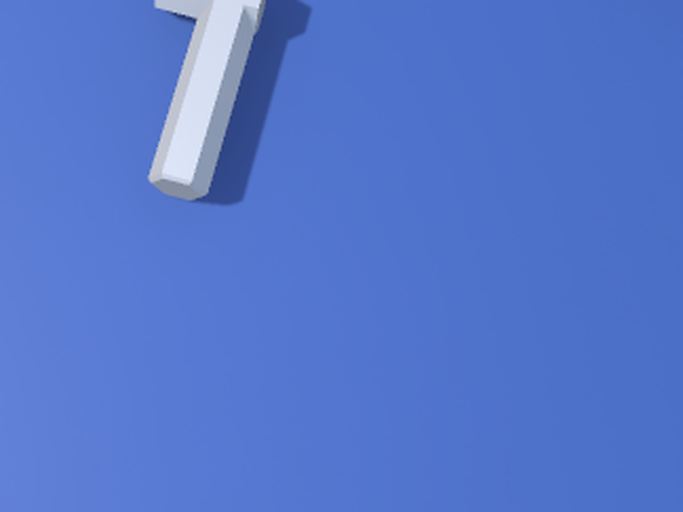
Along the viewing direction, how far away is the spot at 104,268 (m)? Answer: 0.194 m
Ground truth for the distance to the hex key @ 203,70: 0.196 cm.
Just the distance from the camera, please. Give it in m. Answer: Roughly 0.196 m. The 0.196 cm figure must have the wrong number or unit.
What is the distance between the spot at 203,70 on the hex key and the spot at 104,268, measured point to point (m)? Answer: 0.035 m
